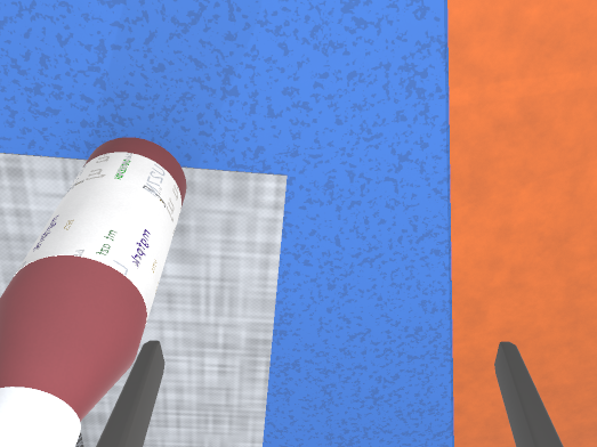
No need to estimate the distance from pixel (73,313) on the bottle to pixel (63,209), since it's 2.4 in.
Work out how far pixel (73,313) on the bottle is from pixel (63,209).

2.4 in

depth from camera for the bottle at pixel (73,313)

7.5 in

